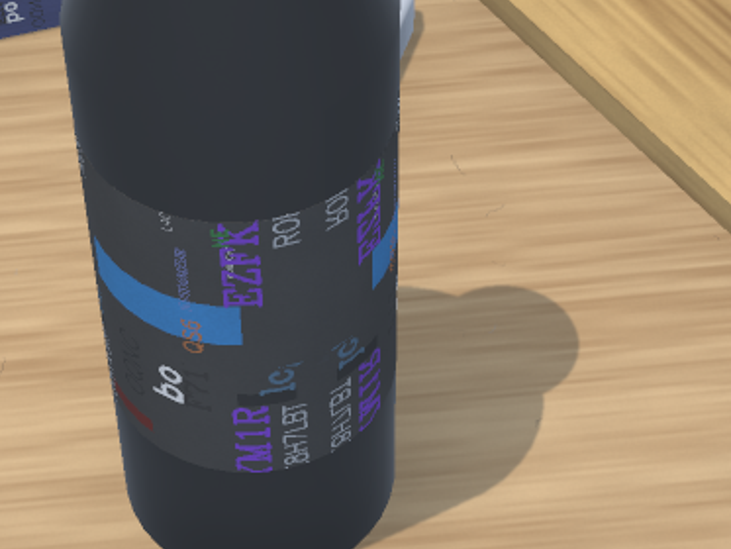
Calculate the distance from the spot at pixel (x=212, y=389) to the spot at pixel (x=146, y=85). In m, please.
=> 0.078
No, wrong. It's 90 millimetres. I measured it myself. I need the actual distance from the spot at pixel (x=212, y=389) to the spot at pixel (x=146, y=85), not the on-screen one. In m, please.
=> 0.09
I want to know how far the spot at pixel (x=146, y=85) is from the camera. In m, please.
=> 0.444
